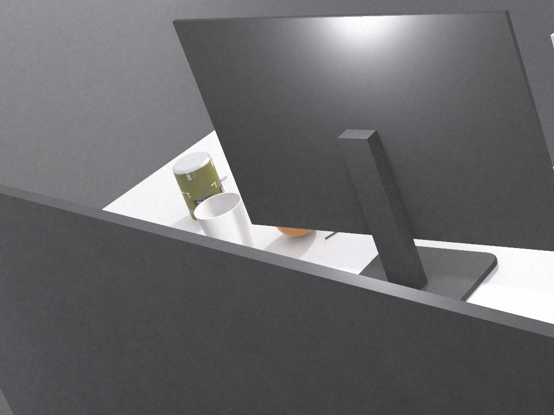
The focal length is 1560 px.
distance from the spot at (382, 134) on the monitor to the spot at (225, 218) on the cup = 0.43 meters
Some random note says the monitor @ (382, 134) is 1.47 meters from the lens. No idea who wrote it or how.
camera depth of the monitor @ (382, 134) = 2.27 meters
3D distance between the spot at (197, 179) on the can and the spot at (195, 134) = 2.16 meters
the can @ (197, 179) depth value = 2.8 meters
